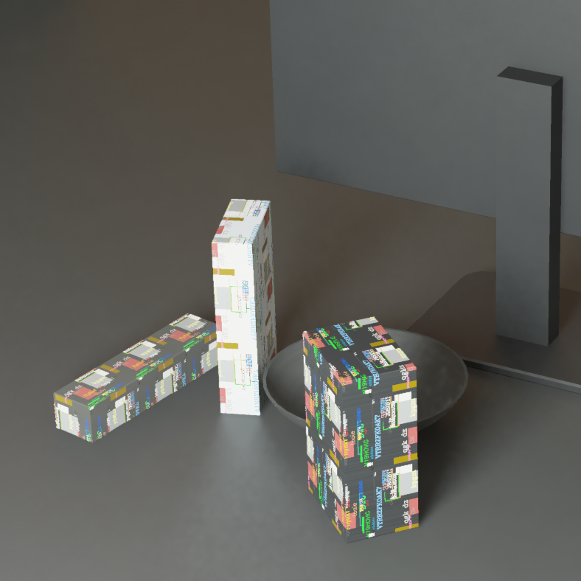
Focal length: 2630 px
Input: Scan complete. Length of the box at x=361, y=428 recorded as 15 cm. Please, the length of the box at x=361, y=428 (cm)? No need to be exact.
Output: 15 cm, as you mentioned.
